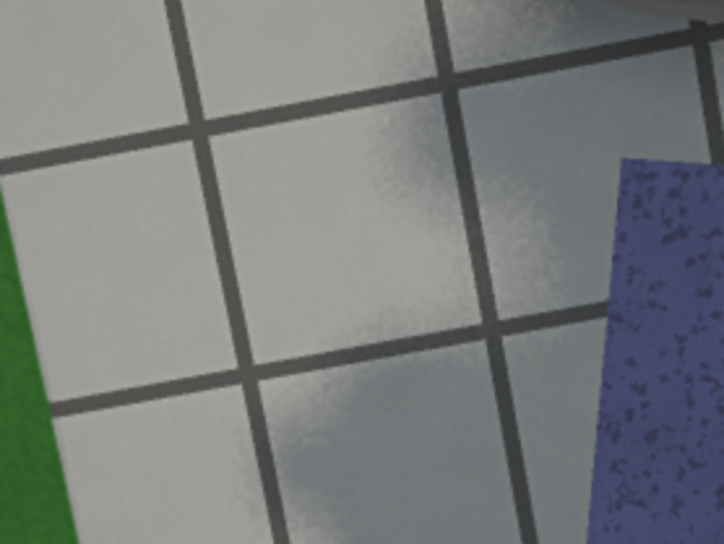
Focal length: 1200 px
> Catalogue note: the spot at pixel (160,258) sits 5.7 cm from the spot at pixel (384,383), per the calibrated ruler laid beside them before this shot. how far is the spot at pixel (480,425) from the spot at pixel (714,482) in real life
The direct distance between the spot at pixel (714,482) and the spot at pixel (480,425) works out to 5.4 cm.
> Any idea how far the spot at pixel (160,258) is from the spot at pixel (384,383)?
In the real scene, the spot at pixel (160,258) and the spot at pixel (384,383) are separated by 5.7 cm, point to point.
